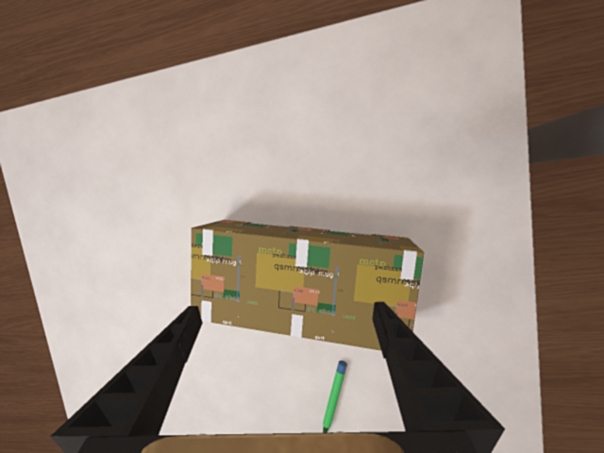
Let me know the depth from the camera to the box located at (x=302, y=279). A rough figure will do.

~28 cm

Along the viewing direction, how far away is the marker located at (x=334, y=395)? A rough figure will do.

~36 cm

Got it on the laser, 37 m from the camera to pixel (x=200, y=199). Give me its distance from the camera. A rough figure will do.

About 37 cm, going by the photo. Is 37 m a typo?

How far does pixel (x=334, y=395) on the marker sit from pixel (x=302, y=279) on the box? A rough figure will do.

~19 cm

